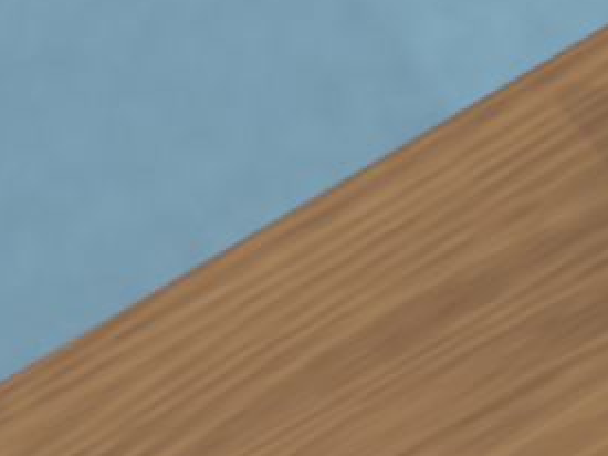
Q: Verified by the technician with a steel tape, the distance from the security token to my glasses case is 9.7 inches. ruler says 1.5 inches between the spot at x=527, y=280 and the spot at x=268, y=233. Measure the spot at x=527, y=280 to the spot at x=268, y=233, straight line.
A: 1.5 inches
